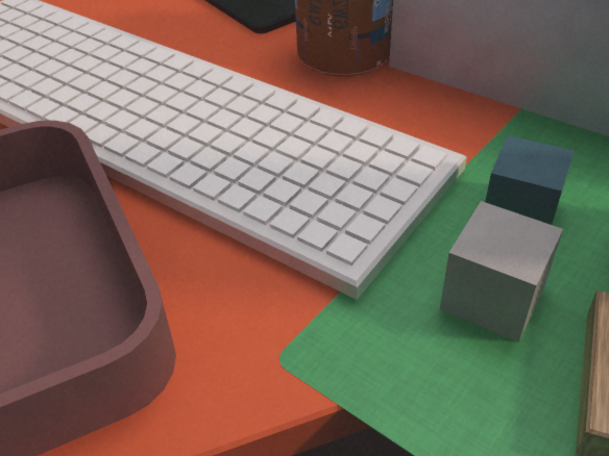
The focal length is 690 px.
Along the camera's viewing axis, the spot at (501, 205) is 39 centimeters out.
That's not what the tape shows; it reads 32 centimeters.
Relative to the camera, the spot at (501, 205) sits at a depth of 32 centimeters.
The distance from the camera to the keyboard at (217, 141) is 36 centimeters.
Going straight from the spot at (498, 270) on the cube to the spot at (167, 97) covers 22 centimeters.
